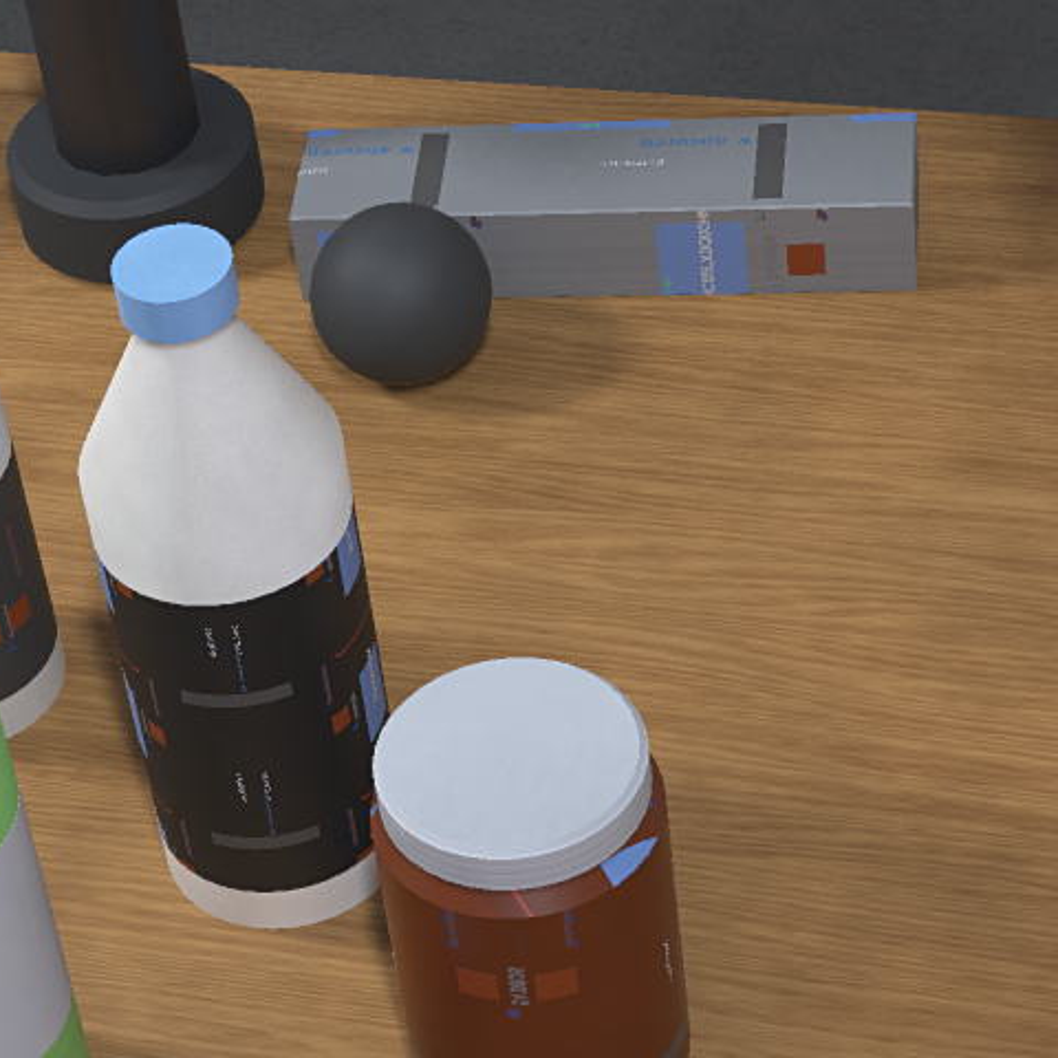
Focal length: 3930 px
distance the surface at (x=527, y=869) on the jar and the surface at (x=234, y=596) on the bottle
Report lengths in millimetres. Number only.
111
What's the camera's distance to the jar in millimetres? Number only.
929
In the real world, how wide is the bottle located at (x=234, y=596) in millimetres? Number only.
66
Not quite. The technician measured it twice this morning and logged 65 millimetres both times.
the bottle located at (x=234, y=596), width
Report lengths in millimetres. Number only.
65
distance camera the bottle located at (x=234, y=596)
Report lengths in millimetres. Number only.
970
